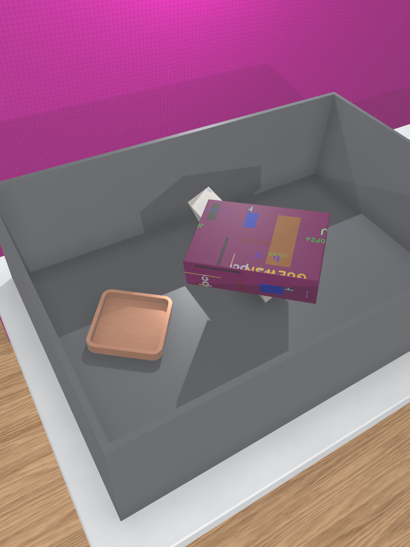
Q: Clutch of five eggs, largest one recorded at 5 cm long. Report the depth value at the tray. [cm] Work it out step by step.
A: Actual span ≈ 10.5 cm
Edge pixels: (93, 319), (167, 329)
Span in the image = √((167 - 93)² + (329 - 319)²) = 75 px
Focal length ≈ 480 px
Depth = focal length × actual span / span in the image = 480 × 10.5 / 75 = 67.2 cm
